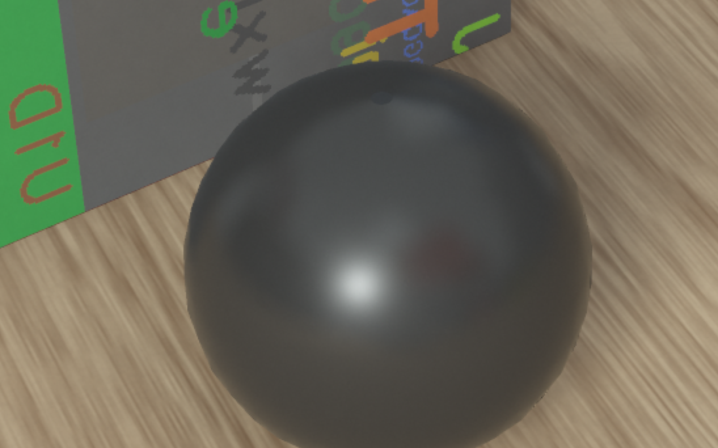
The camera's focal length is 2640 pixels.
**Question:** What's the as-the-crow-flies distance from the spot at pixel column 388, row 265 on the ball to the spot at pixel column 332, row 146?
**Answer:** around 1.3 cm

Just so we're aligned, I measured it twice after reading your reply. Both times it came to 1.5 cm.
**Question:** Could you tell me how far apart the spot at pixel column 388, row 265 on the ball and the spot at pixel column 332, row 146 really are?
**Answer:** 1.5 cm

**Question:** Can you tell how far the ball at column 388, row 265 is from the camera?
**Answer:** around 28.1 cm

